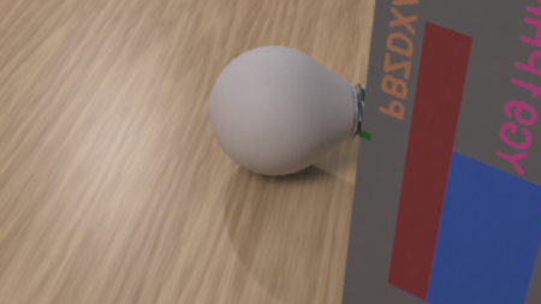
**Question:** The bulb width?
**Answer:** 1.3 inches

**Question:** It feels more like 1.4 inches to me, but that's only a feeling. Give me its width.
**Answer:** 1.3 inches

